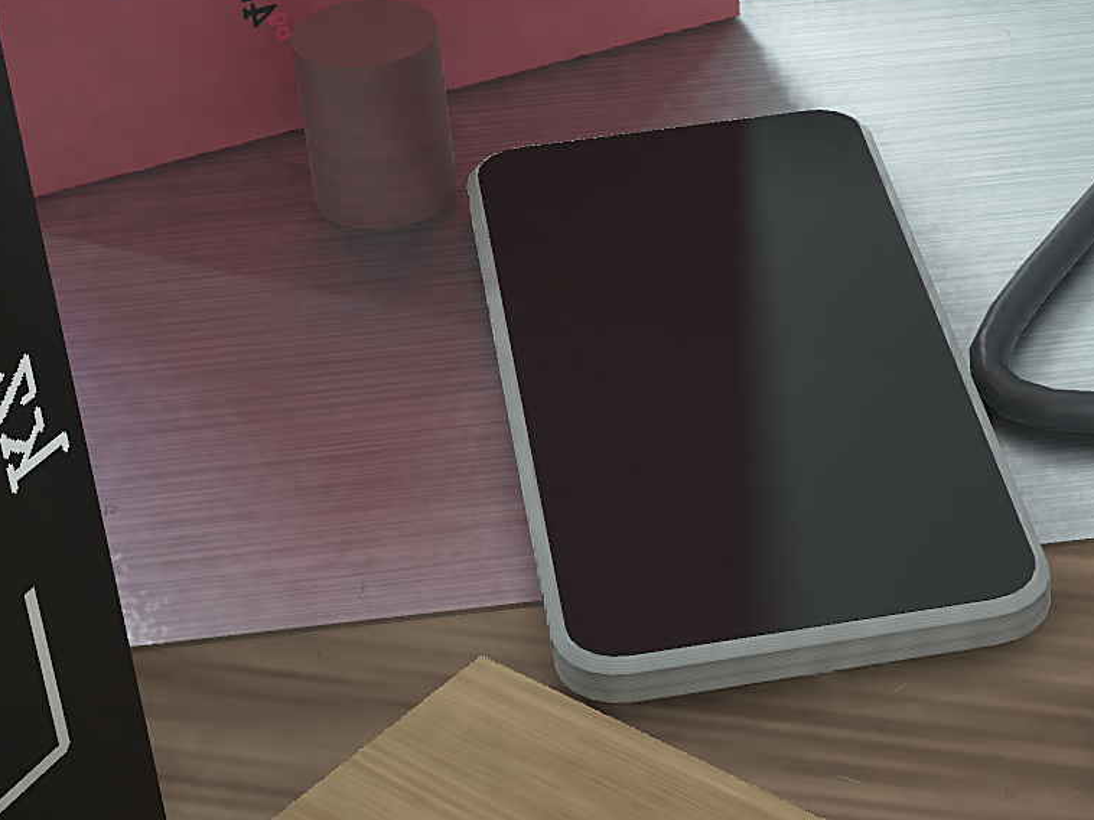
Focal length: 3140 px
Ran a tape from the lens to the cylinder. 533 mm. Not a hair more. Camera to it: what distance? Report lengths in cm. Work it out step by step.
Distance from the camera = 53.3 cm (given)
Answer: 53.3 cm
